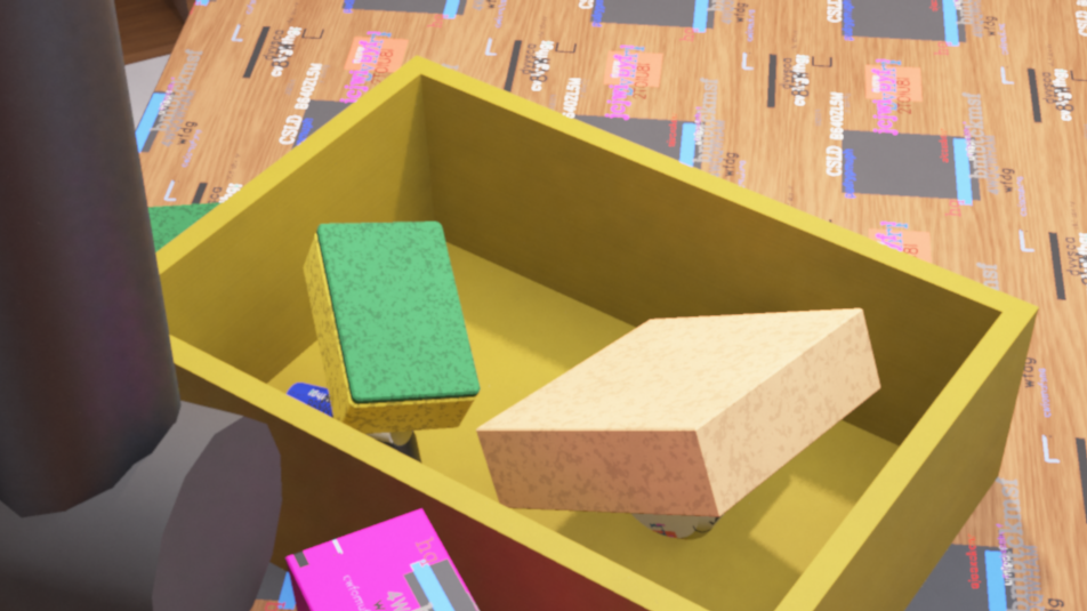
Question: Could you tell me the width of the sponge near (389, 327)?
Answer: 0.071 m

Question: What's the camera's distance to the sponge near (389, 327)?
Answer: 0.845 m

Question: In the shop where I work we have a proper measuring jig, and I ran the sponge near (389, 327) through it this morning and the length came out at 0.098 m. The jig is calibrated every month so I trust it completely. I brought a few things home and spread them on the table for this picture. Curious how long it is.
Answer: 0.098 m

